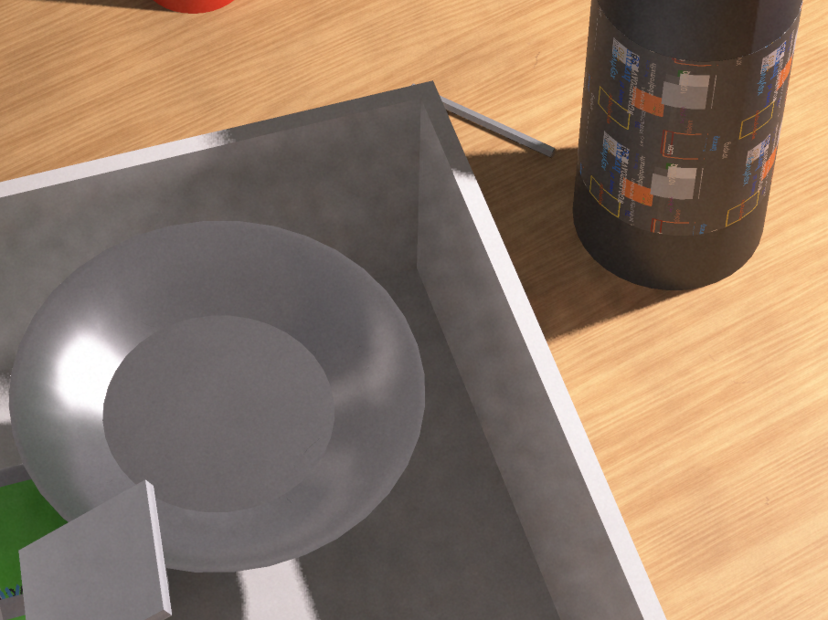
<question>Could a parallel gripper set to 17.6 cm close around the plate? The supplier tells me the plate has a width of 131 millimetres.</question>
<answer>yes</answer>
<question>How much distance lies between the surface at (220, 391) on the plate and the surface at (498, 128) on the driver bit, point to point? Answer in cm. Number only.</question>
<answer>20.1</answer>
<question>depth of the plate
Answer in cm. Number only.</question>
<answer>96.8</answer>
